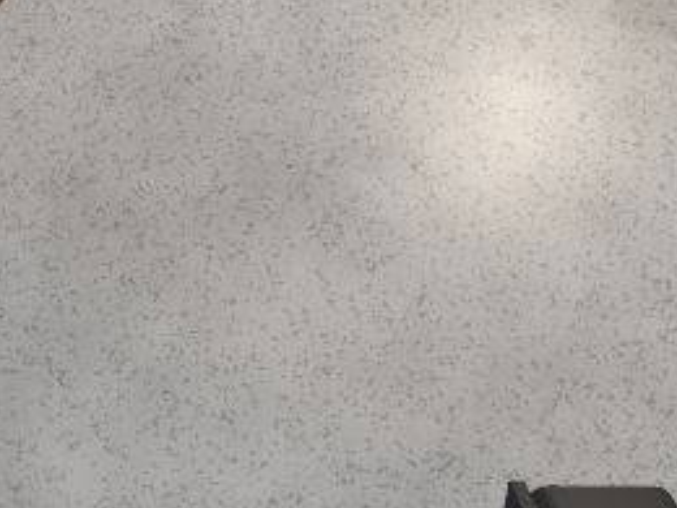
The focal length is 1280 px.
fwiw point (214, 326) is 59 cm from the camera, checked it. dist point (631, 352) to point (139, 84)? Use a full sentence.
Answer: A string stretched from point (631, 352) to point (139, 84) would measure 27 cm.
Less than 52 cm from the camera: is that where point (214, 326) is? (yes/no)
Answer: no
